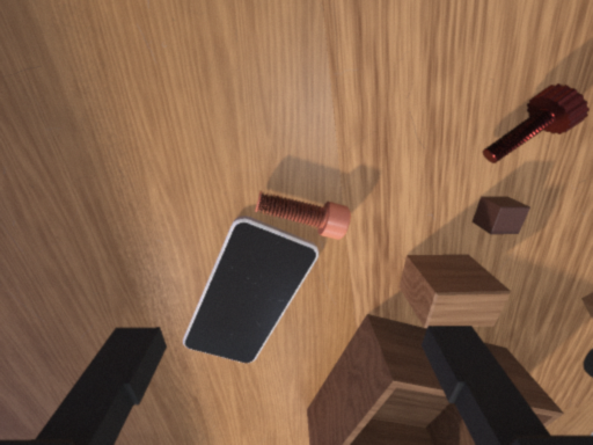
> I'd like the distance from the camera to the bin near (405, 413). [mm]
323 millimetres
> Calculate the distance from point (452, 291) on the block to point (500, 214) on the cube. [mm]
64 millimetres
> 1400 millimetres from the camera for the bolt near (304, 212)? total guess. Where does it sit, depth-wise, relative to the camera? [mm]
179 millimetres
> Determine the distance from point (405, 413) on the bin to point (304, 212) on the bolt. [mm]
308 millimetres
